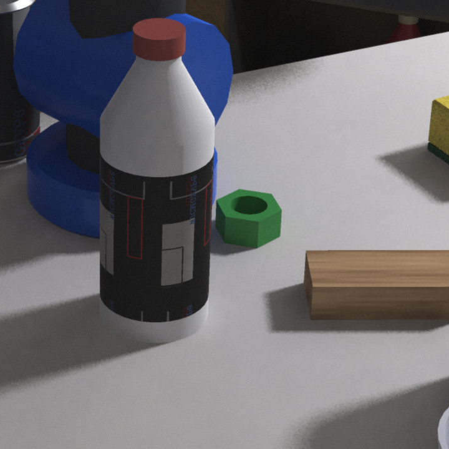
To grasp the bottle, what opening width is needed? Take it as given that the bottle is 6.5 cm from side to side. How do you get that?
Physical size ~ 6.5 cm (as stated)
So the width is 6.5 cm.
